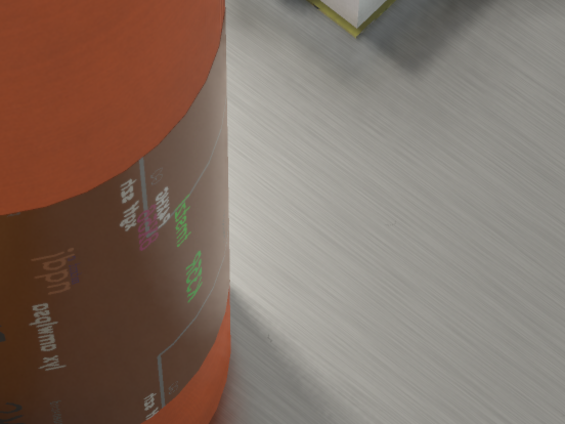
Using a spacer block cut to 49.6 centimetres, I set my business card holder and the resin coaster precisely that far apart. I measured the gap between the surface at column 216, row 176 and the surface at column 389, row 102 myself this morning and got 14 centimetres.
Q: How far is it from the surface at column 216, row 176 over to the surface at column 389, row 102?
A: 14 centimetres
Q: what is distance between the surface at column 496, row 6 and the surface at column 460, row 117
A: 3.4 centimetres
